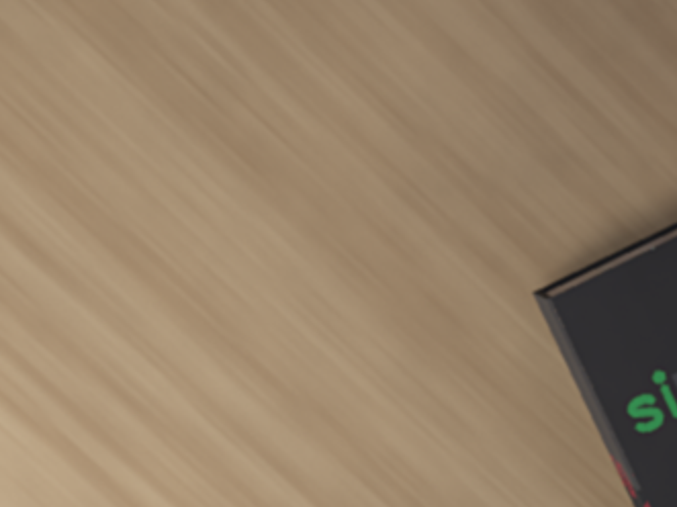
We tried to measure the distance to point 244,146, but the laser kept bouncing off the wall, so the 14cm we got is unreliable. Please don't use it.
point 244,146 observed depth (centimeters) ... 26
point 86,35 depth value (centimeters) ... 26
